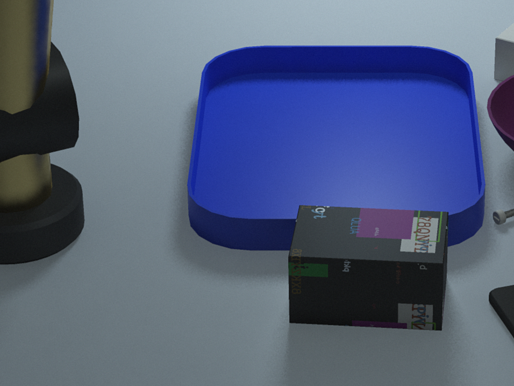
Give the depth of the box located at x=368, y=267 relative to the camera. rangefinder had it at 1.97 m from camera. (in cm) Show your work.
Depth = 197.0 cm (as stated)
So the depth is 197.0 cm.
